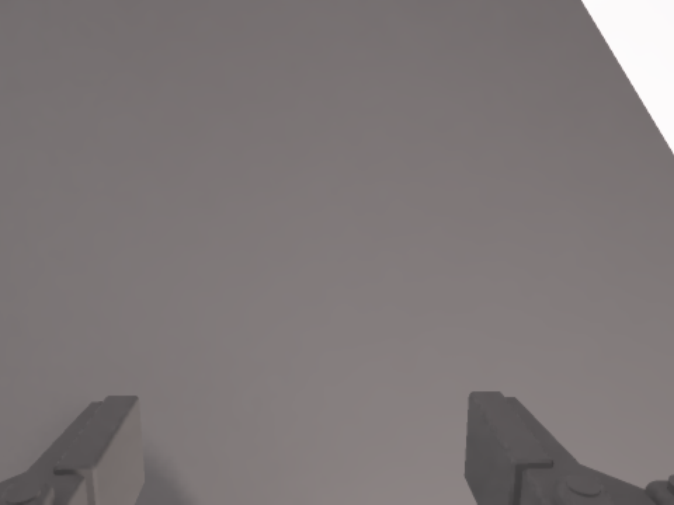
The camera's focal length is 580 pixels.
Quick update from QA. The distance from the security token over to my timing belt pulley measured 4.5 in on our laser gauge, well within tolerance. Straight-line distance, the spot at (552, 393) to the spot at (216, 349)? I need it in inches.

8.8 in

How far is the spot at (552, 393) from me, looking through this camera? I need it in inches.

15.5 in

